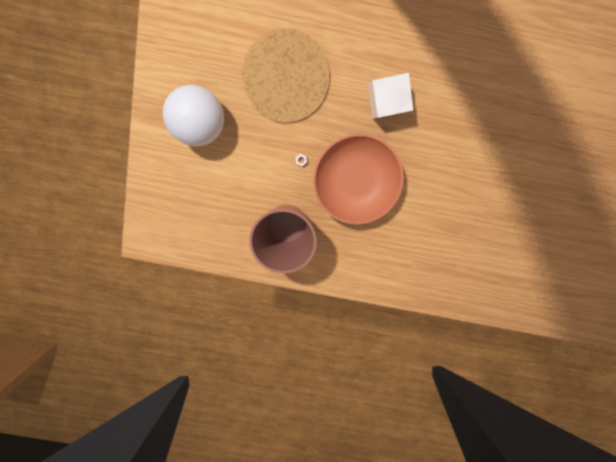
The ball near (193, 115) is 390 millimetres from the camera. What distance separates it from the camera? 390 millimetres
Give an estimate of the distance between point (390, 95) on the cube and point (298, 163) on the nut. 133 millimetres
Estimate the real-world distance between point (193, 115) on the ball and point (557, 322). 564 millimetres
